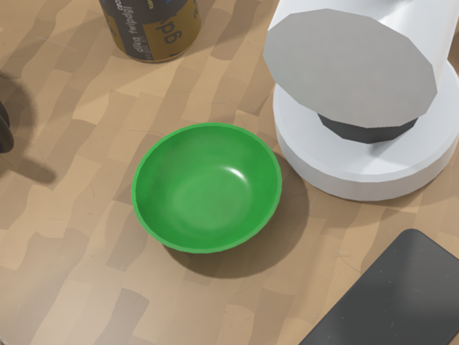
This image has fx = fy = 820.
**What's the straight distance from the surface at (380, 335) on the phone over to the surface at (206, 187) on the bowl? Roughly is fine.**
17 centimetres.

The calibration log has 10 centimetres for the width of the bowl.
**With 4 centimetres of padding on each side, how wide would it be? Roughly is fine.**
18 centimetres.

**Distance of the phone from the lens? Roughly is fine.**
52 centimetres.

